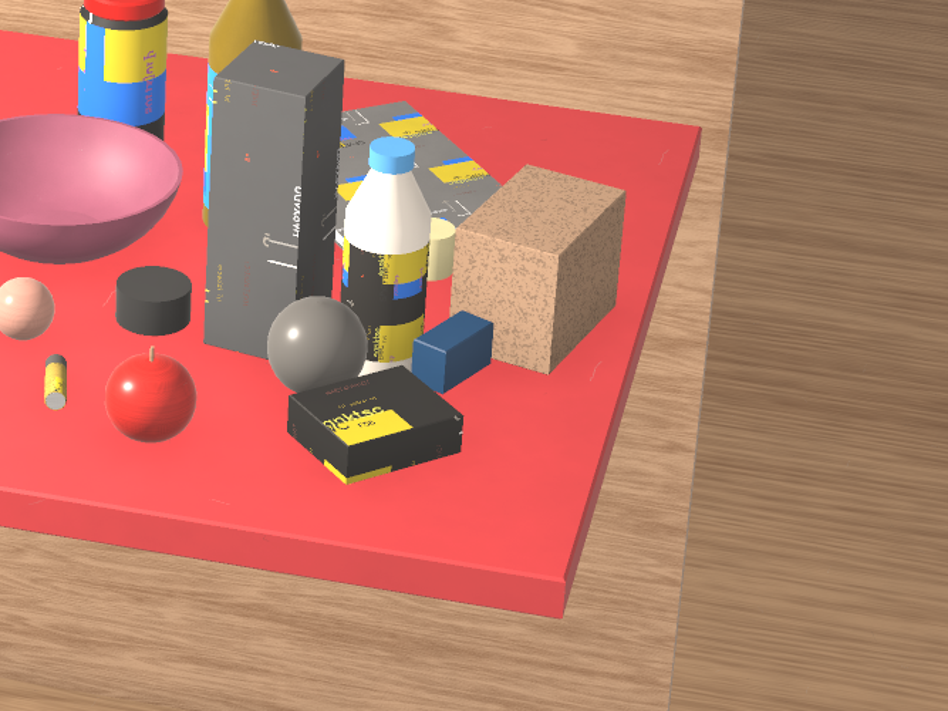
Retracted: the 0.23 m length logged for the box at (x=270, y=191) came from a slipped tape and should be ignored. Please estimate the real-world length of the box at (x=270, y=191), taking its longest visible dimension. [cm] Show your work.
Distance: about 242.5 cm
Edge pixels: (263, 357), (280, 46)
Span in the image = sqrt((280 - 263)^2 + (357 - 46)^2) = 311 px
Focal length: about 3610 px
Physical span = distance * span in the image / focal length = 242.5 * 311 / 3610 = 20.9 cm
